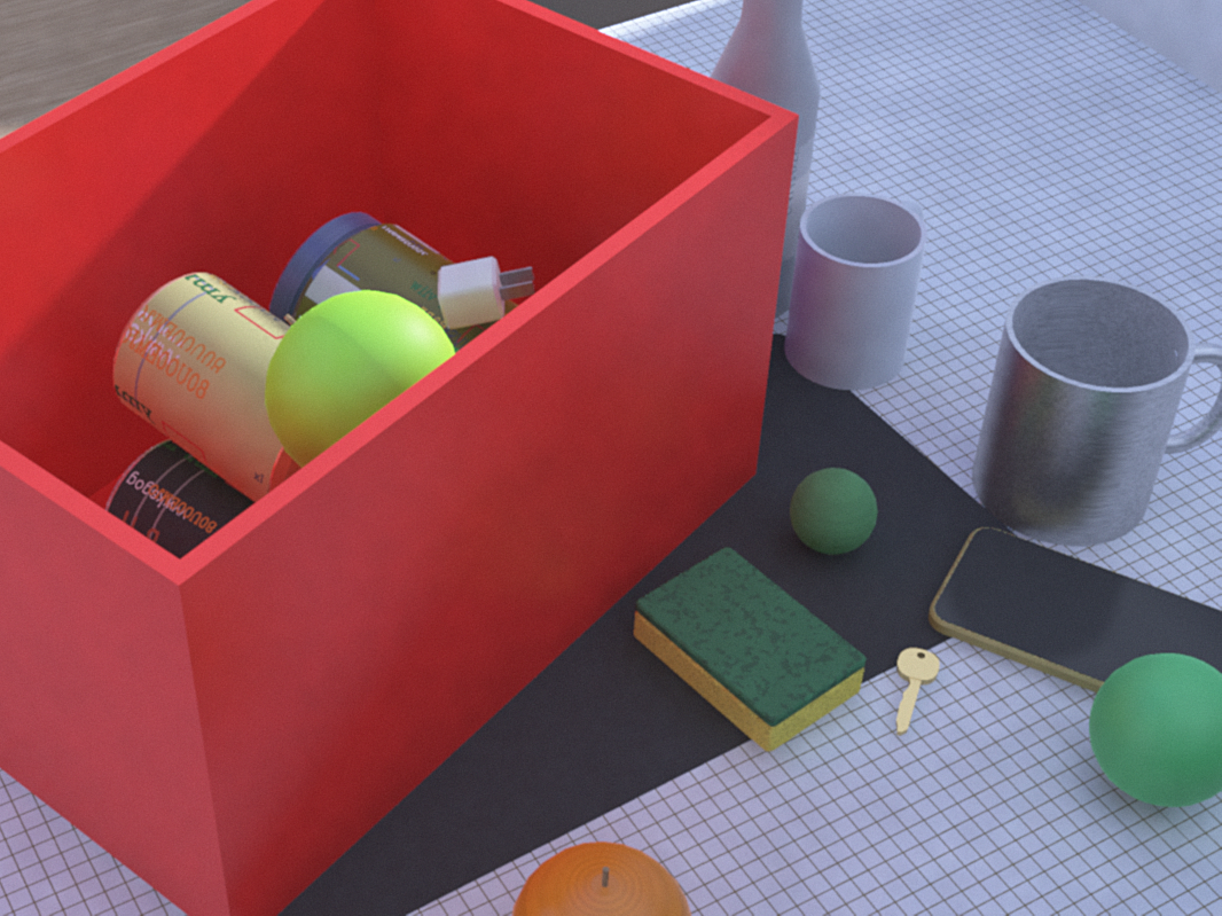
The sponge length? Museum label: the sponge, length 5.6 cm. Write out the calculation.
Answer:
Actual span = 5.6 cm (from the question)
No estimate is needed, so the answer is 5.6 cm.
